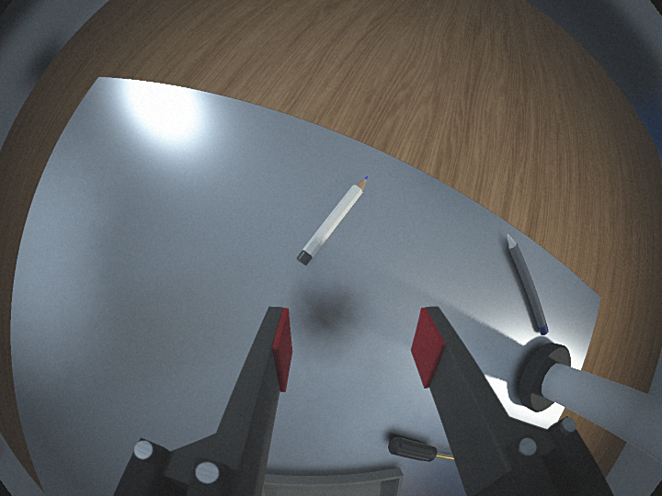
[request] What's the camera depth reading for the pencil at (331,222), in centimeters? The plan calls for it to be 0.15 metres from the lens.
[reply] roughly 20.9 cm
